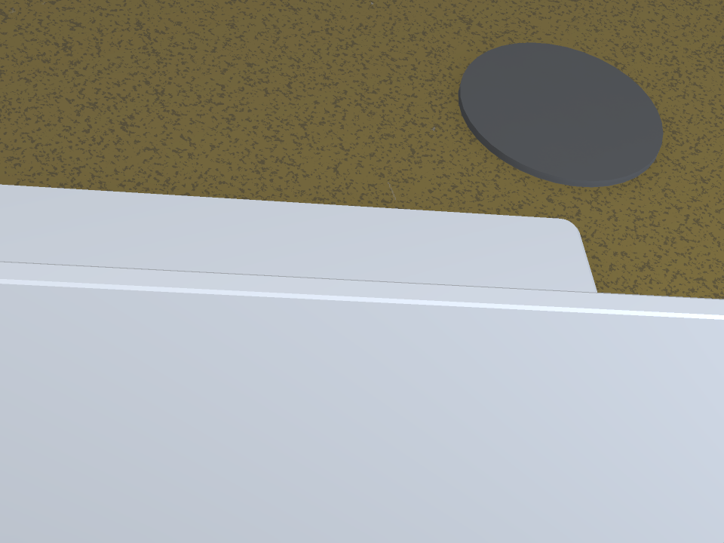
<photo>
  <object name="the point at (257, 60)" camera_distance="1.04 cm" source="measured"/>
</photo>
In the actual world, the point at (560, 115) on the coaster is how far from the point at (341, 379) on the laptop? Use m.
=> 0.395 m
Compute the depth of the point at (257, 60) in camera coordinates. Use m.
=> 1.04 cm can't be right. It looks like about 1.04 m.
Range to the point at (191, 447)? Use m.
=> 0.715 m
